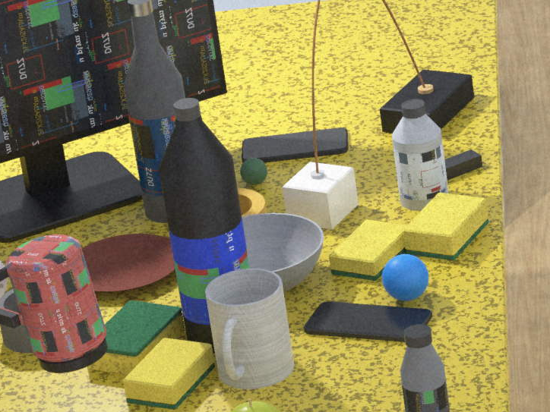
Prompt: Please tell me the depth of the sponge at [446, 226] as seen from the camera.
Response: ~12.5 ft

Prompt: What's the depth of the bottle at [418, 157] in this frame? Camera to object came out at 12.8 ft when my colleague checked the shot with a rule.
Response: 12.8 ft

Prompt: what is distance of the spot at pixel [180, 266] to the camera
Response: ~11.9 ft

